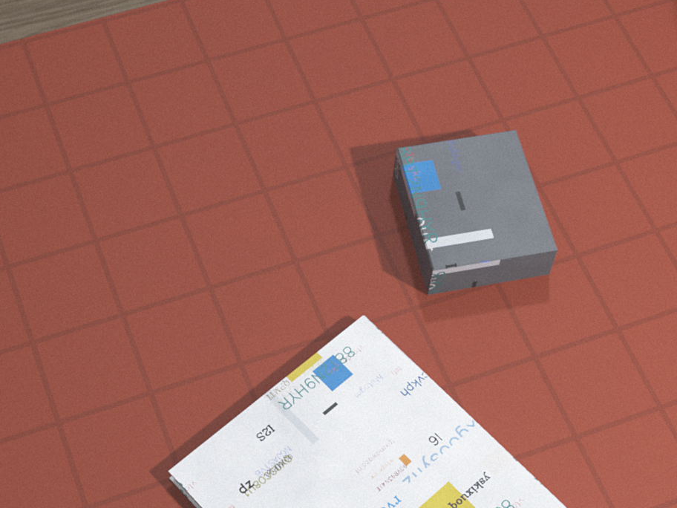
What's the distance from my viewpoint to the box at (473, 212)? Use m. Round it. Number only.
0.84
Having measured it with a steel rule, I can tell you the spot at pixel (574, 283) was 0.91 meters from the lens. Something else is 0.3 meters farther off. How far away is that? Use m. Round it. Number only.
1.21
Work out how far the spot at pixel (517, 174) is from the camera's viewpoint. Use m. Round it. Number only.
0.91
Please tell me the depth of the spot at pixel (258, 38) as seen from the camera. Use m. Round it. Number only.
1
